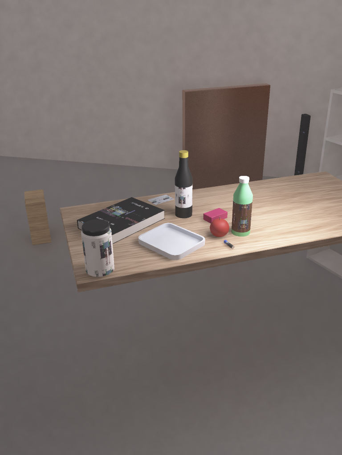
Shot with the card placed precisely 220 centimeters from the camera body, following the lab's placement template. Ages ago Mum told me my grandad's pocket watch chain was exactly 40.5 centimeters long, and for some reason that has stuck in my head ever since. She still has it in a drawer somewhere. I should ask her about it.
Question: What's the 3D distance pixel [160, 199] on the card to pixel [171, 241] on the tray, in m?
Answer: 0.41m

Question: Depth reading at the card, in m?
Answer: From what you told me, 2.2m.

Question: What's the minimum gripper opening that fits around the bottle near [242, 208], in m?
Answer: 0.07m wide.

